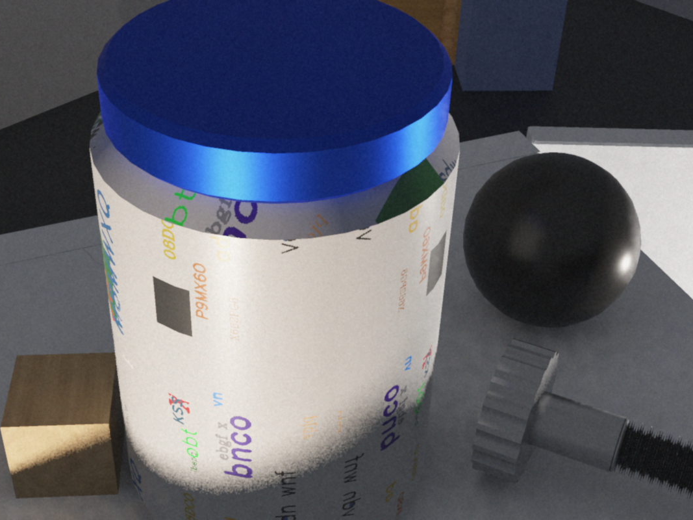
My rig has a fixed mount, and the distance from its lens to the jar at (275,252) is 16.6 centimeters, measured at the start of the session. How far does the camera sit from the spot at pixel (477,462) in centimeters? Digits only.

22.7

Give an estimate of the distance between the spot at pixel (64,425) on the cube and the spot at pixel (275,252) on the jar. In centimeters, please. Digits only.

7.6

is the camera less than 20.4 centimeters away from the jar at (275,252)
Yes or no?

yes

